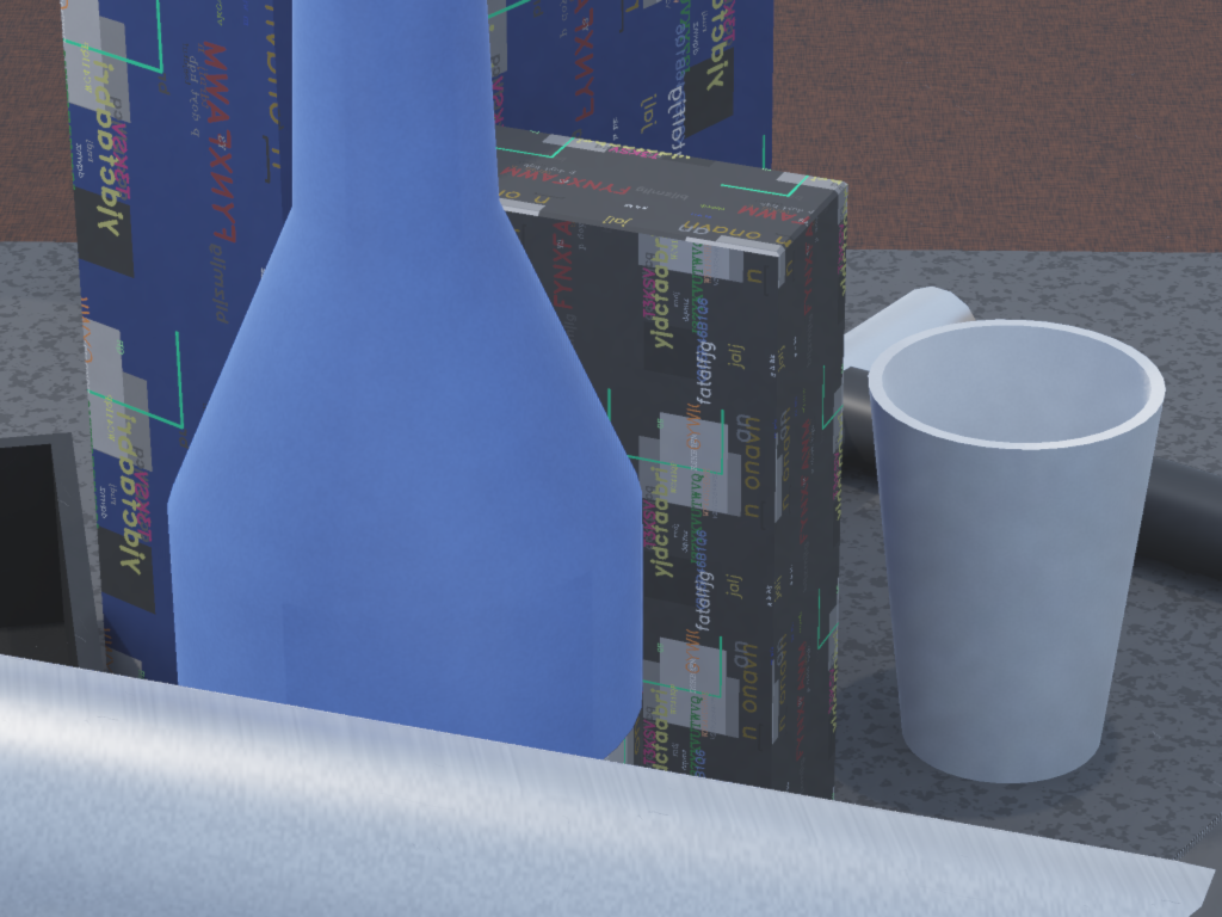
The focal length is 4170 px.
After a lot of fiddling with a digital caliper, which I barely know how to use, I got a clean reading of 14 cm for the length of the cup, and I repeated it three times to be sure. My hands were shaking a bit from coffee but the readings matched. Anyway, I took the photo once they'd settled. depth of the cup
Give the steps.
Actual size ≈ 14.0 cm (as stated)
Edges: (944, 772), (1028, 320)
Size in pixels = sqrt((1028 - 944)^2 + (772 - 320)^2) = 460 px
Distance = focal length * actual size / size in pixels = 4170 * 14.0 / 460 = 126.9 cm
